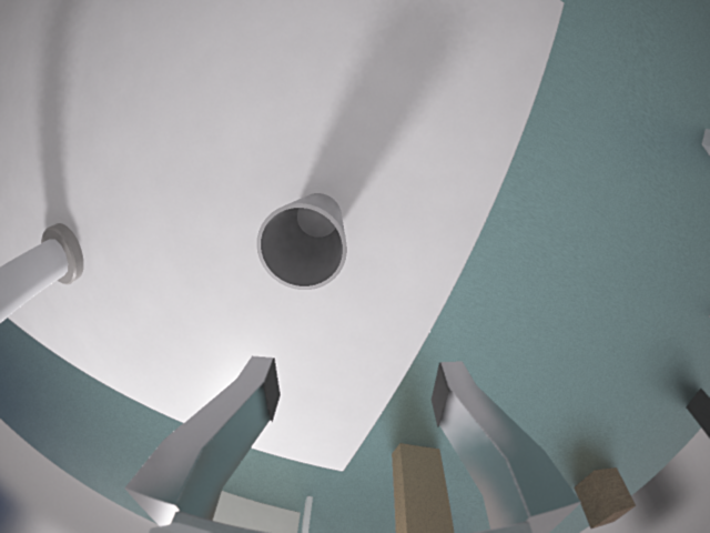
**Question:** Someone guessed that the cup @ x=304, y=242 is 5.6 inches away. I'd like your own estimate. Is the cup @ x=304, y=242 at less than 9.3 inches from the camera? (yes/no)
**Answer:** No

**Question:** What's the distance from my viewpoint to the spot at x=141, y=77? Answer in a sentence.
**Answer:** The depth is 9.7 inches.

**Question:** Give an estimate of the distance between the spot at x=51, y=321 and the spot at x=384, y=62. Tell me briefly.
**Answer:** Close to 26.1 inches.

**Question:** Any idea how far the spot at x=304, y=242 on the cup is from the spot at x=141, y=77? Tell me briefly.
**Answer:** Looks like 10.3 inches.

